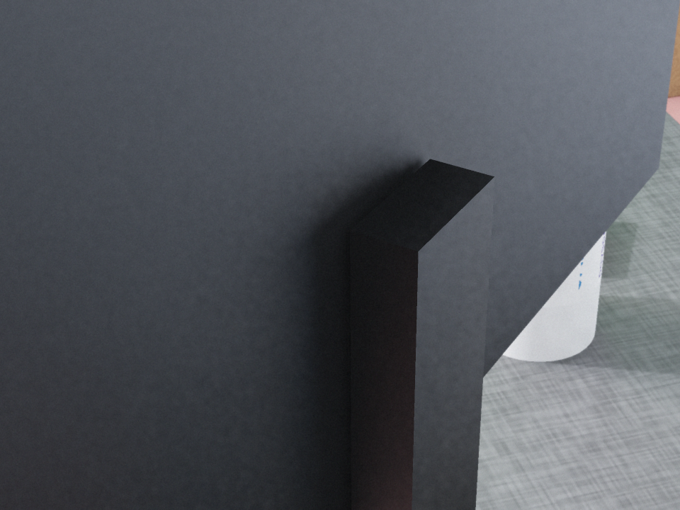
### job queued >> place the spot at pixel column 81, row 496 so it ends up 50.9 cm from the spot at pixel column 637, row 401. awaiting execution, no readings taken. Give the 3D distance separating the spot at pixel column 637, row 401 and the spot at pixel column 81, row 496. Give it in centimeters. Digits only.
52

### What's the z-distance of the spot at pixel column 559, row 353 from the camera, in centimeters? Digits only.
86.8

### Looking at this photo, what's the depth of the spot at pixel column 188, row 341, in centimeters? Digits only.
40

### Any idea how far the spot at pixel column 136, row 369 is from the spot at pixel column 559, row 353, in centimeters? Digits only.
52.2

